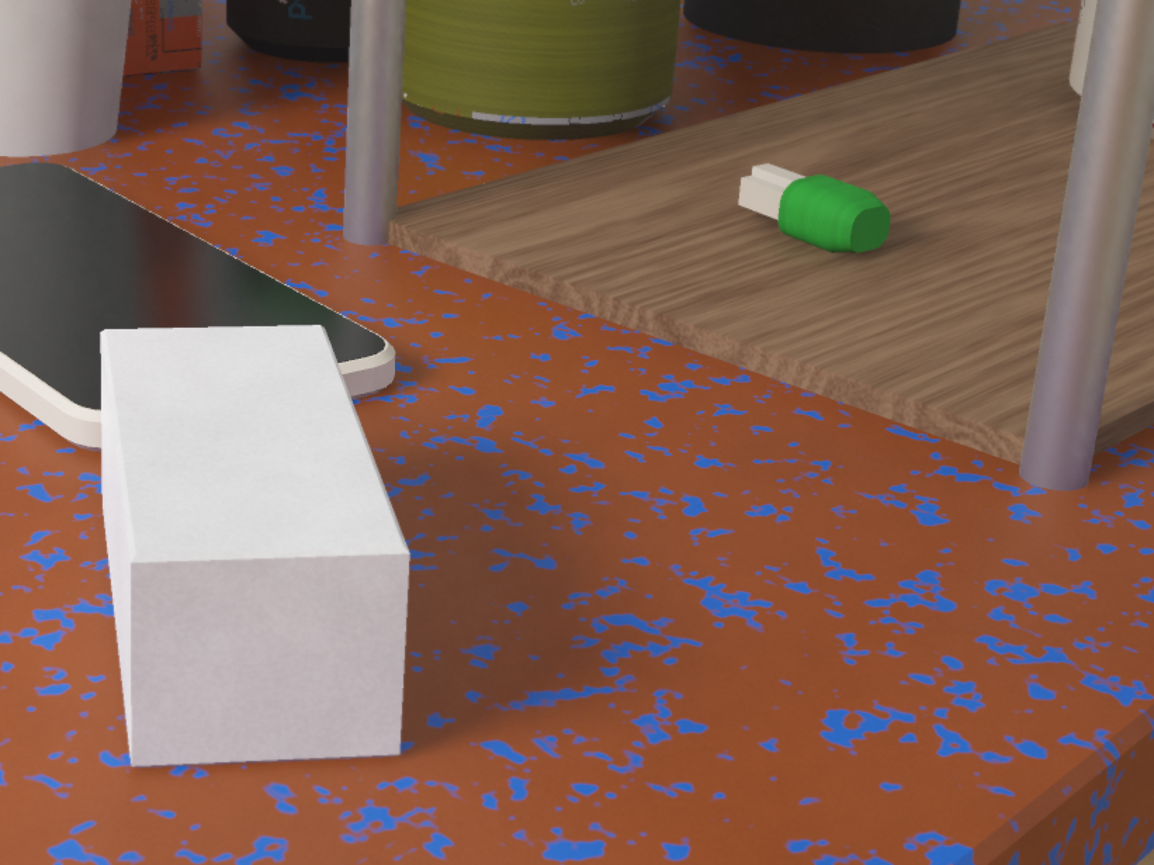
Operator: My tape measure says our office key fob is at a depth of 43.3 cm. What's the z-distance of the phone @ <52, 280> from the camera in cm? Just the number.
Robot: 47.9
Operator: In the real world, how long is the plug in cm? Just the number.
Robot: 3.7
